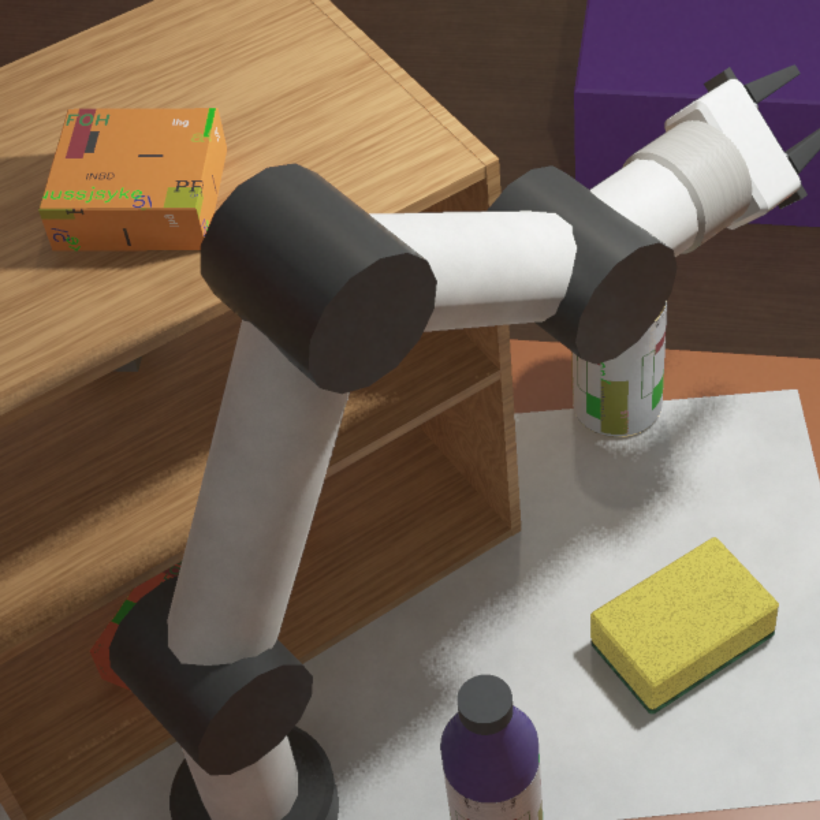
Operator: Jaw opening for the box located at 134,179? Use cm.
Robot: Approx. 8.7 cm
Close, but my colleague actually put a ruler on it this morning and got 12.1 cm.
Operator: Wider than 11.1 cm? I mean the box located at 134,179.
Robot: Yes
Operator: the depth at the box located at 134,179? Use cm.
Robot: Approx. 122.8 cm
